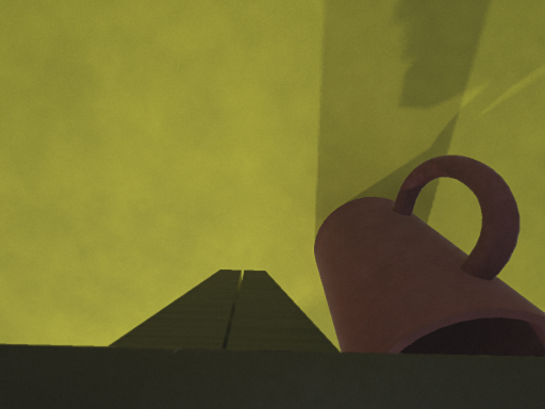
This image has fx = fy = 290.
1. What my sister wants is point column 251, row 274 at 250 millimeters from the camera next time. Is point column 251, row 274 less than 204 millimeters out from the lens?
Yes
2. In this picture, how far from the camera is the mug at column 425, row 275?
102 millimeters
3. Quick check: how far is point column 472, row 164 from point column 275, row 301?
91 millimeters
